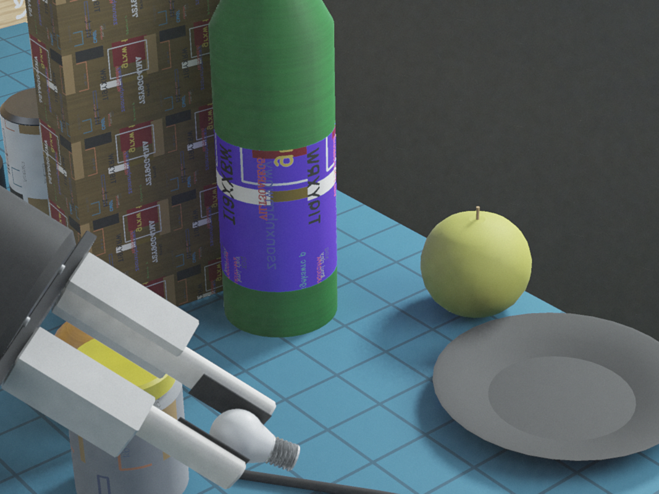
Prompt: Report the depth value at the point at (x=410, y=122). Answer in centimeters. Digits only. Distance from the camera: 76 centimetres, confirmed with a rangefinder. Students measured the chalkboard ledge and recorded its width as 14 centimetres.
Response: 76

